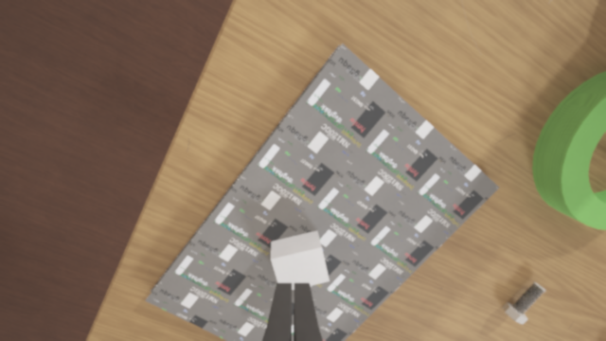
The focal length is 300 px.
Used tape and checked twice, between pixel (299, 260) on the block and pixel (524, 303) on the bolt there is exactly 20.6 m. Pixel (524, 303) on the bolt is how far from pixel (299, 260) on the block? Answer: Roughly 20.6 cm. The 20.6 m figure must have the wrong number or unit.
